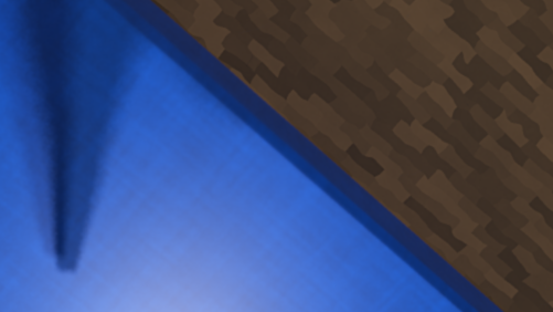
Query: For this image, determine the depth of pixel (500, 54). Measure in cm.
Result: ~92.8 centimetres
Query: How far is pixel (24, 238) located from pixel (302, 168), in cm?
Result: ~5.8 centimetres
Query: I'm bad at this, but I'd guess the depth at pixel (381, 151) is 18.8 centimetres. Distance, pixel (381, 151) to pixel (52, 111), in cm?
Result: ~86.8 centimetres
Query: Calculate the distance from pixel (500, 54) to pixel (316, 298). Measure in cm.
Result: ~87.8 centimetres
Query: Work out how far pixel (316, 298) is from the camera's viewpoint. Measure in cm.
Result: ~13.1 centimetres
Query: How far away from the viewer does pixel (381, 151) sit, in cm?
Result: ~96.4 centimetres
